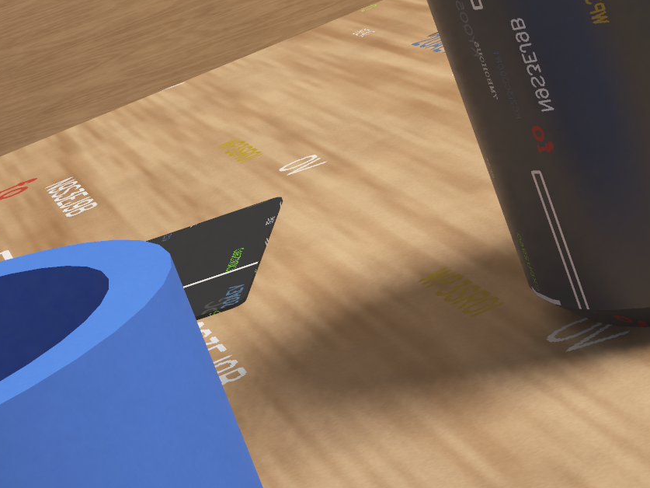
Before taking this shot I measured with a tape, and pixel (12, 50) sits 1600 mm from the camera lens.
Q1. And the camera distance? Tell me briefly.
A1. Depth: 1600 mm.

